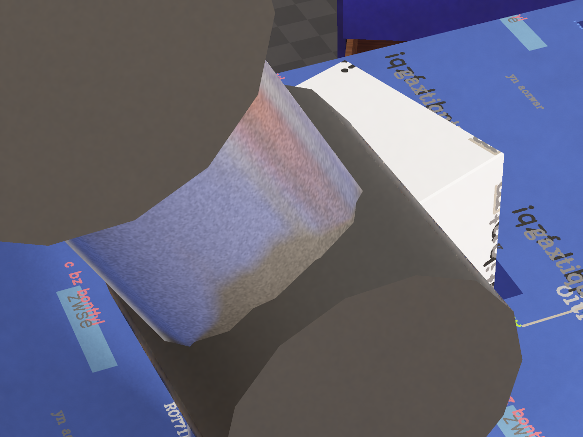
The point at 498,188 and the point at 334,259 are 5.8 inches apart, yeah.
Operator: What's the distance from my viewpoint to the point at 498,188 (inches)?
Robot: 20 inches.
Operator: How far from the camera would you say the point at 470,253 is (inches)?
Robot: 20.3 inches.
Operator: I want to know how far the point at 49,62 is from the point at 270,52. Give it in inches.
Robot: 66.5 inches.
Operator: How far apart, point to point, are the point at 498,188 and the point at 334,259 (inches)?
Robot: 5.8 inches.
